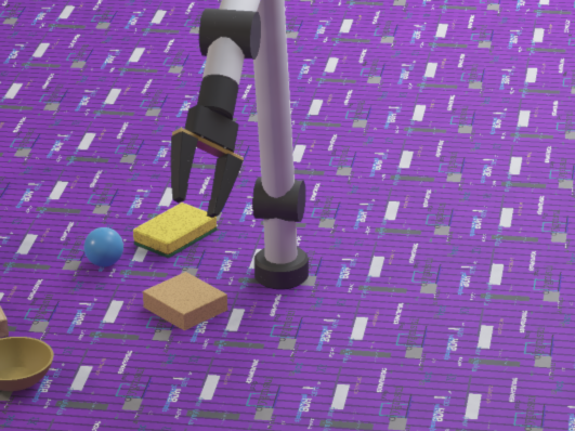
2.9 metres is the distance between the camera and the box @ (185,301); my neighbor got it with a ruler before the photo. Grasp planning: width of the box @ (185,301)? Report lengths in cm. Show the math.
Distance from the camera = 290.0 cm (as stated)
Edge pixels: (156, 314), (214, 287)
Size in the image = √((214 − 156)² + (314 − 287)²) = 64 px
Focal length ≈ 2120 px
Real size = distance from the camera × size in the image / focal length = 290.0 × 64 / 2120 = 8.8 cm
